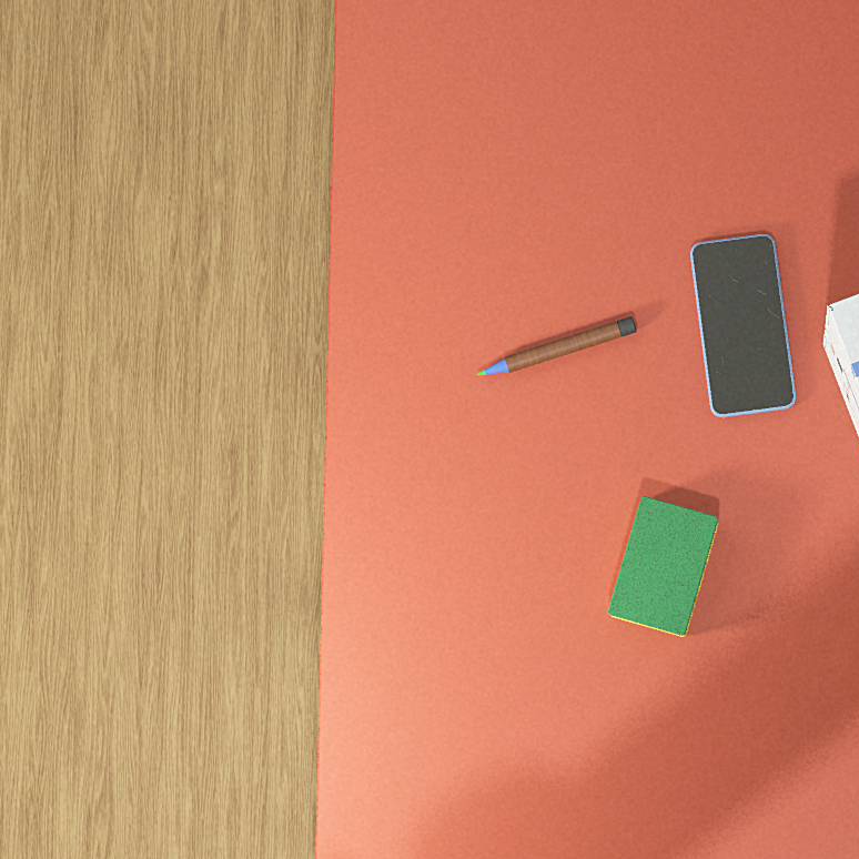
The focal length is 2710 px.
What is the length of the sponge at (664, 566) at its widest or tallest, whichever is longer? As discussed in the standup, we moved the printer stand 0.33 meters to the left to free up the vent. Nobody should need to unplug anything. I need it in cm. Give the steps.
Distance ≈ 217.7 cm
Edges: (646, 626), (681, 506)
Span in the image = √((681 − 646)² + (626 − 506)²) = 125 px
True span = distance × span in the image ÷ focal length = 217.7 × 125 ÷ 2710 = 10.0 cm
